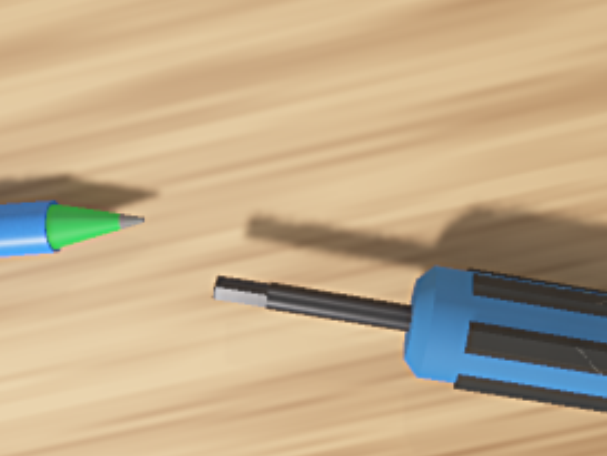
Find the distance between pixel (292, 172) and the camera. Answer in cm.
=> I'd say 20.4 centimeters.
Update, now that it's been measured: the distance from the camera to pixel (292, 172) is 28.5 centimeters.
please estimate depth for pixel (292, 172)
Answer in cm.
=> 28.5 centimeters, going by the figure you gave.
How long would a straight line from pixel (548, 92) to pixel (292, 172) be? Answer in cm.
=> 7.2 centimeters
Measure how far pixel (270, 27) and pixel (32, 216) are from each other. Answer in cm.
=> I get 8 centimeters.
